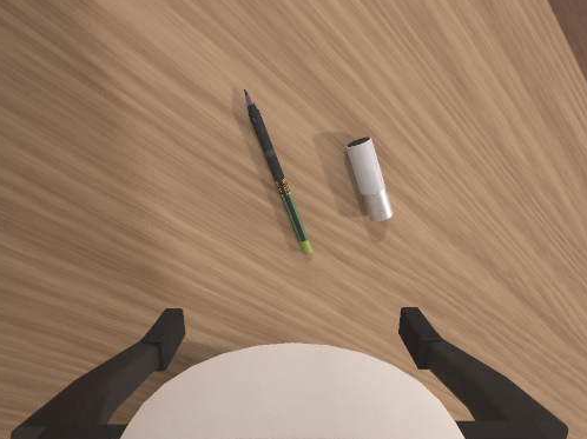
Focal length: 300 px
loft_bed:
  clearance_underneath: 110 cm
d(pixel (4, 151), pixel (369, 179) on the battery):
24.2 cm.
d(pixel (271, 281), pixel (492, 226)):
25.8 cm.
